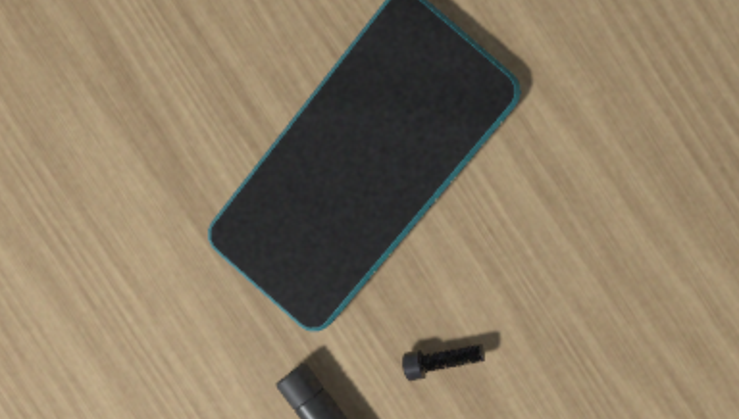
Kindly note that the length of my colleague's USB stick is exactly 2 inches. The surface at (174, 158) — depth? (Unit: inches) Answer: 15.4 inches
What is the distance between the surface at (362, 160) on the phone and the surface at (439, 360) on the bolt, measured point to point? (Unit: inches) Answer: 3.5 inches
